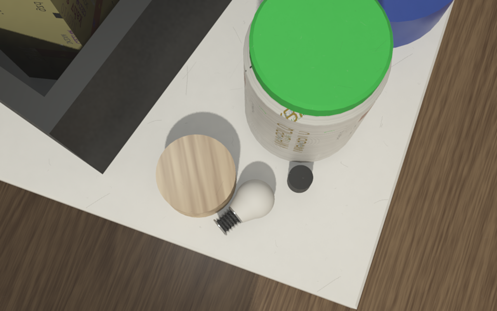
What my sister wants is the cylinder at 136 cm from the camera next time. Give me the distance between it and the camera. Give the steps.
True span ≈ 5.3 cm
Edges: (168, 146), (226, 204)
Span in the image = √((226 - 168)² + (204 - 146)²) = 82 px
Focal length ≈ 650 px
Depth = focal length · true span / span in the image = 650 · 5.3 / 82 = 42.0 cm
